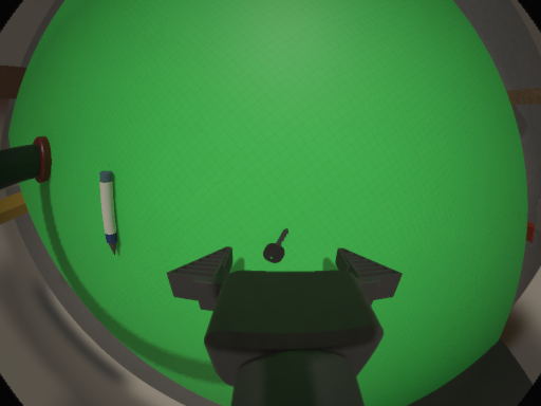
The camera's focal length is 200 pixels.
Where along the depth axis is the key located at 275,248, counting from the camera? 19.6 centimeters
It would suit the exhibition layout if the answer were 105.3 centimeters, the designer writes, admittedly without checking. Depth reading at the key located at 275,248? 19.6 centimeters
